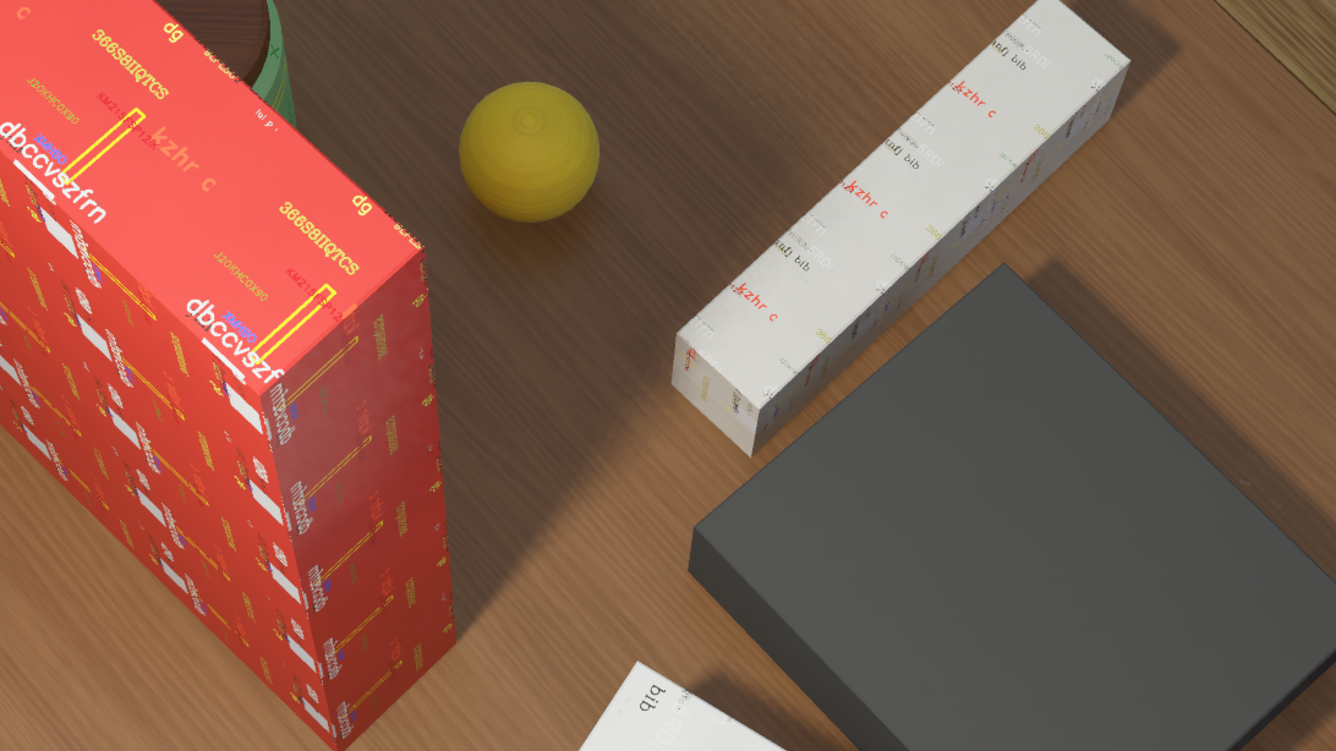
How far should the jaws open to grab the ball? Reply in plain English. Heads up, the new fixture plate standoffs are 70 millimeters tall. In reality, the ball is 48 millimeters wide.
